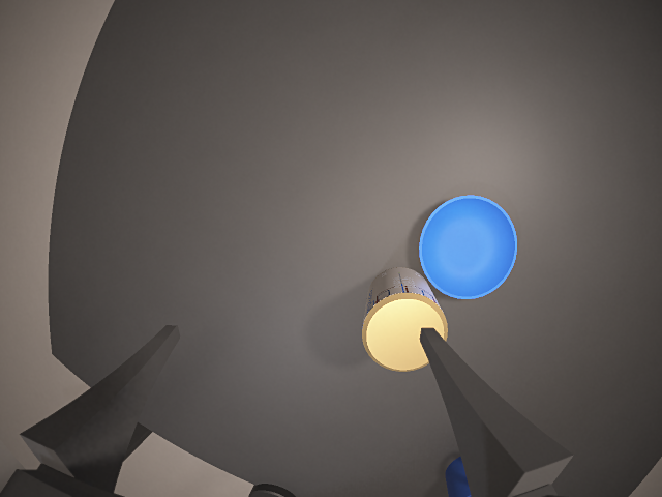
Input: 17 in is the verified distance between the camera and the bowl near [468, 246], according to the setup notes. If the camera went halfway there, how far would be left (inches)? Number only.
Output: 8.5
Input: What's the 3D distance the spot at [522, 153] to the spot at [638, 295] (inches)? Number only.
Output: 14.3
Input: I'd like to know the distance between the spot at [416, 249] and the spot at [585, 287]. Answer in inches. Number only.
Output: 12.2
